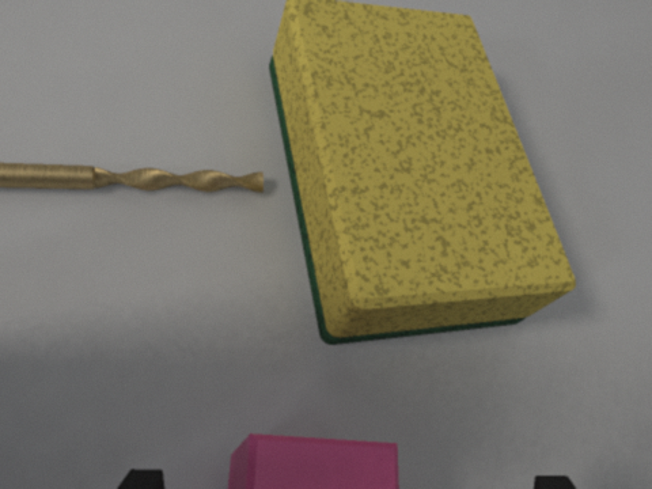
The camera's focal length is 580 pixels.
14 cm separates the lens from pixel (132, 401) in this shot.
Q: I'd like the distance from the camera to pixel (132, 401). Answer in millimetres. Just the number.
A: 140
